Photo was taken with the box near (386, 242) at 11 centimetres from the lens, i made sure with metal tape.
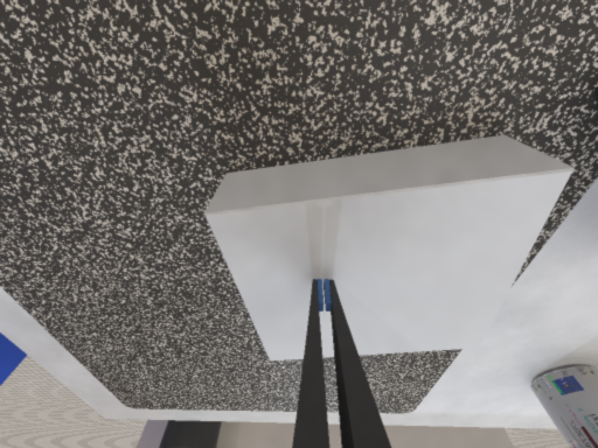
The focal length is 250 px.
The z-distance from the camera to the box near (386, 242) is 11 centimetres.
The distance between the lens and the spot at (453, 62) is 10 centimetres.
